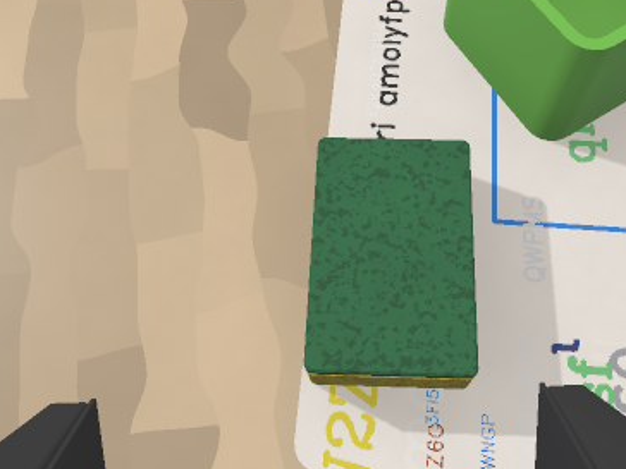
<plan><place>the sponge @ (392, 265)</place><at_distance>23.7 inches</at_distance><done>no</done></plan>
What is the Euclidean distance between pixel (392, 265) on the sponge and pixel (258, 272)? It's about 2.9 inches.
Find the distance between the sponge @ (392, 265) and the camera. I'd say 12.1 inches.
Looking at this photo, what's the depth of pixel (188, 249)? Around 13.9 inches.
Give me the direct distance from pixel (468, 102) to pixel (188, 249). About 6.7 inches apart.
